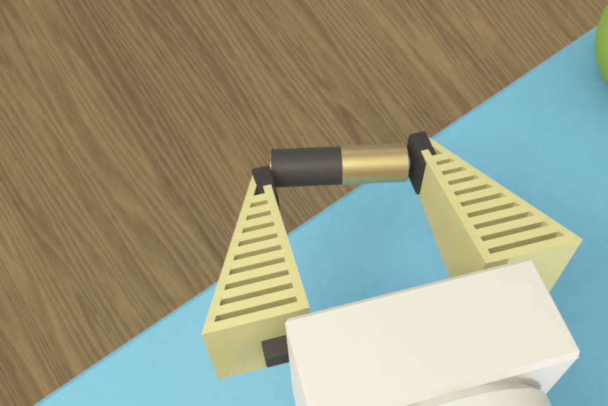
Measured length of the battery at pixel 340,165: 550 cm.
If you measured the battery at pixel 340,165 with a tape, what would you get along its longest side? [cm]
It looks closer to 5 cm, so I'd double-check that 550 cm.
